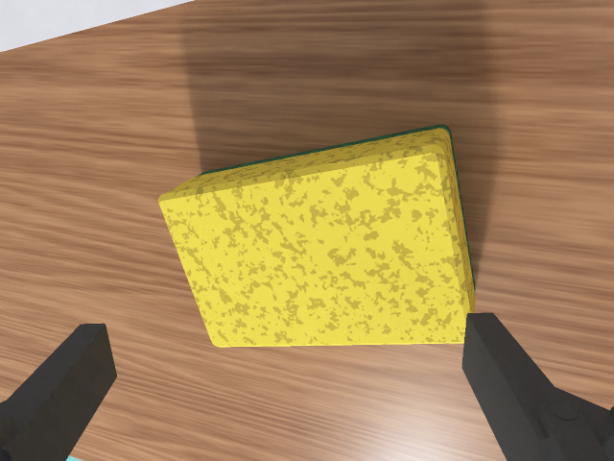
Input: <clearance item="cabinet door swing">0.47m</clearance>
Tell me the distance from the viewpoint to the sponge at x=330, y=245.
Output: 0.159m
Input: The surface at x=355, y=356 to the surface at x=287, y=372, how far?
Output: 0.04m
